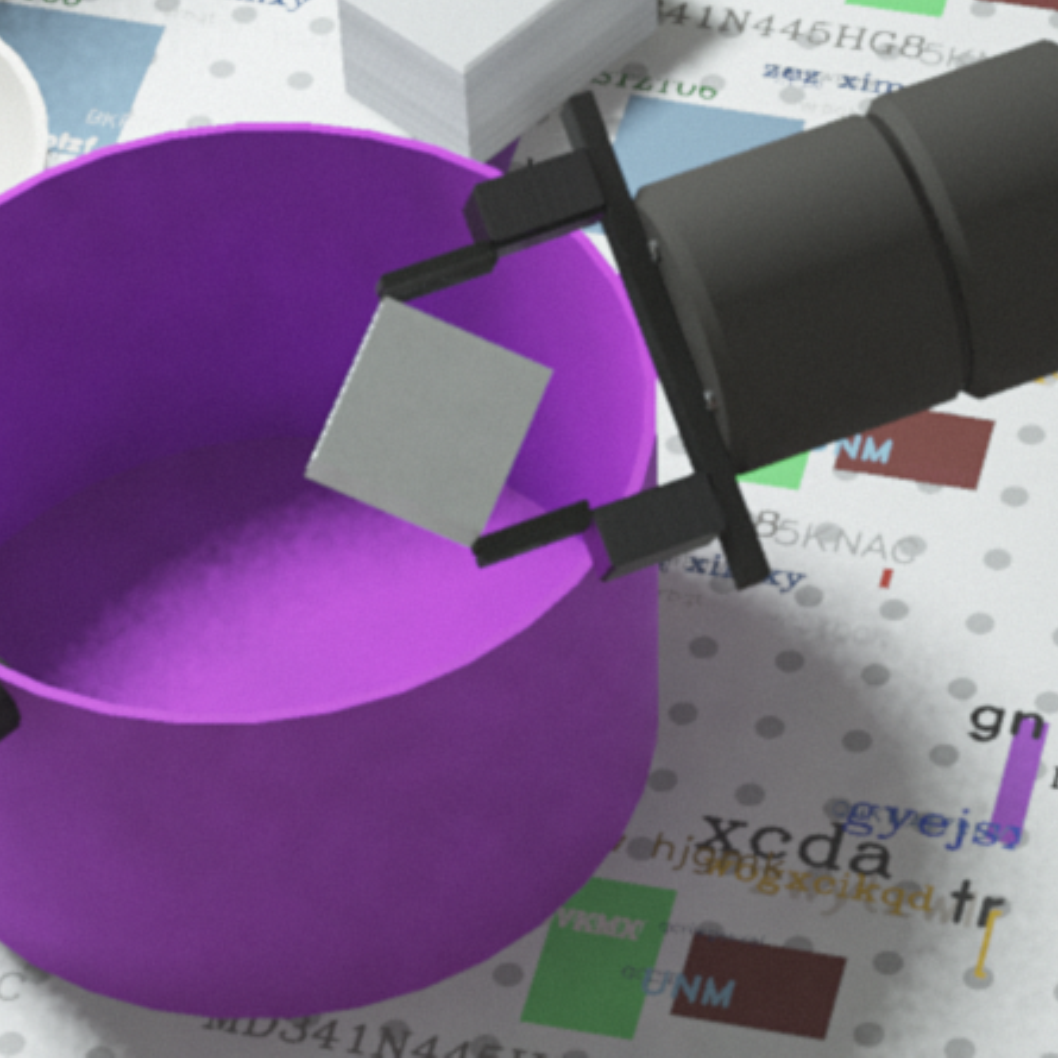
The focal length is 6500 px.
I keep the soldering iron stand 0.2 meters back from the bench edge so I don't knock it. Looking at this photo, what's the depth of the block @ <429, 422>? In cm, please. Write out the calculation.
True size: about 3.8 cm
Edges: (346, 387), (512, 459)
Size in pixels = sqrt((512 - 346)^2 + (459 - 387)^2) = 181 px
Distance from the camera = focal length * true size / size in pixels = 6500 * 3.8 / 181 = 136.5 cm
